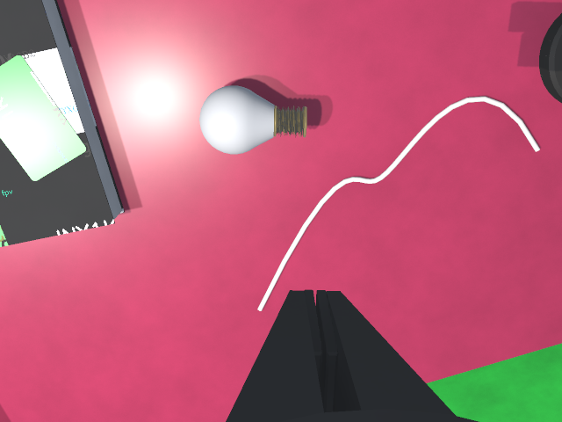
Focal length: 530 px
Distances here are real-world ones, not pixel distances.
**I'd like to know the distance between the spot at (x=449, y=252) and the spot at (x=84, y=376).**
37.8 centimeters

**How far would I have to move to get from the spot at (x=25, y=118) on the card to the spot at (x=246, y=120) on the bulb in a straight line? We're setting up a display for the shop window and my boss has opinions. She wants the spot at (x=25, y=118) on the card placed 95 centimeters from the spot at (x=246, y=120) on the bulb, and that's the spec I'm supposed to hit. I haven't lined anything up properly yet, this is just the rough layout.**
17.6 centimeters

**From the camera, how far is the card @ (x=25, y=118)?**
42.5 centimeters

